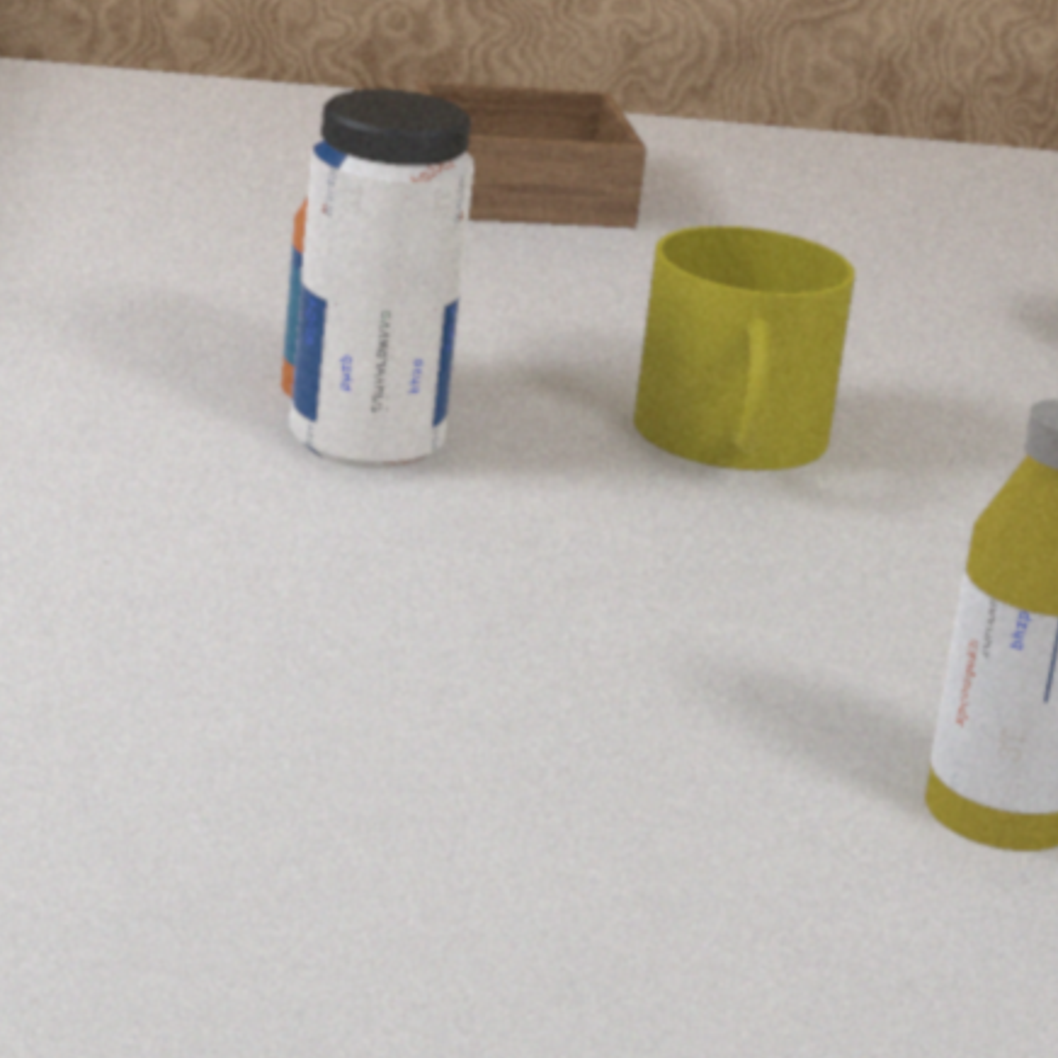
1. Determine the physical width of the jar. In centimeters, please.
6.3
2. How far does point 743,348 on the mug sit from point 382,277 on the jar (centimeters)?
16.3
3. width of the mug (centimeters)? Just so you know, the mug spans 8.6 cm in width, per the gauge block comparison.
8.6
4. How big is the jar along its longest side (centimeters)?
15.5
